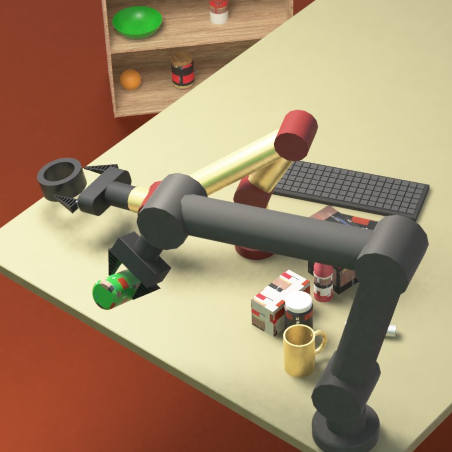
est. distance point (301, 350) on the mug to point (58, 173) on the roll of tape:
2.7 feet.
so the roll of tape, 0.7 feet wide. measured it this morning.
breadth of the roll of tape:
0.7 feet.
